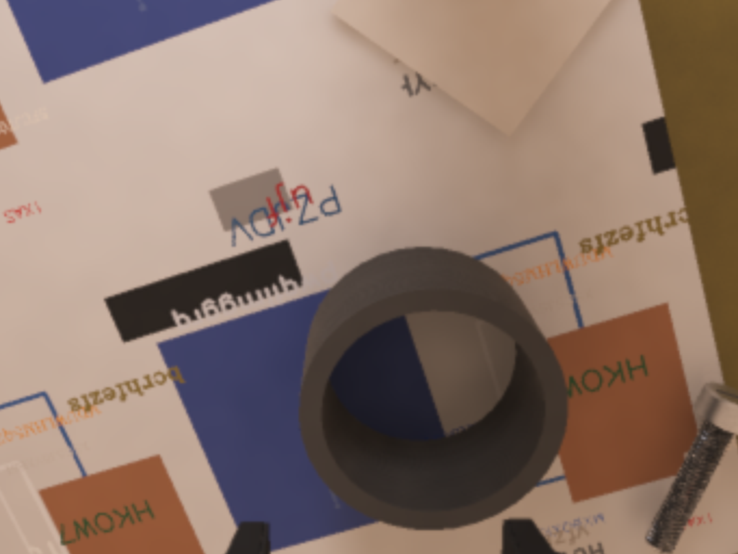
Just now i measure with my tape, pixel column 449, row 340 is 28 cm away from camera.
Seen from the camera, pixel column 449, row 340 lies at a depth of 28 cm.
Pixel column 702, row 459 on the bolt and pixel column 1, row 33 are 28.3 cm apart.
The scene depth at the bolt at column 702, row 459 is 28.2 cm.
